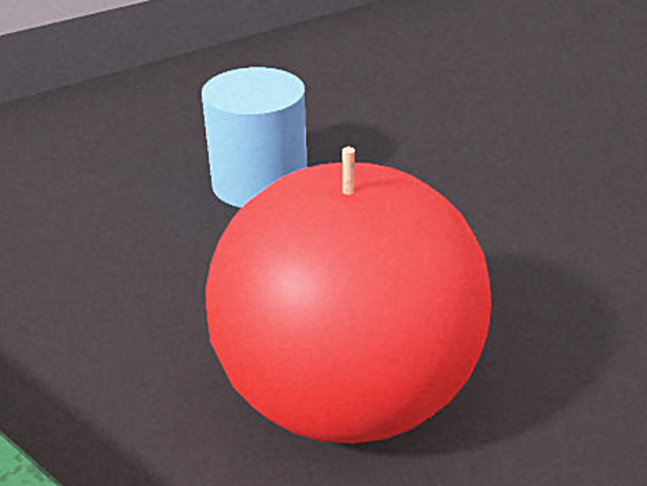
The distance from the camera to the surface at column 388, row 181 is 7.5 inches.
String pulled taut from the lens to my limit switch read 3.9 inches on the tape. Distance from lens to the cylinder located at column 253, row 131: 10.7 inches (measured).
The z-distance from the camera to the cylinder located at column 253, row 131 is 10.7 inches.
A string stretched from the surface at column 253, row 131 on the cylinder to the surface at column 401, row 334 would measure 4.6 inches.
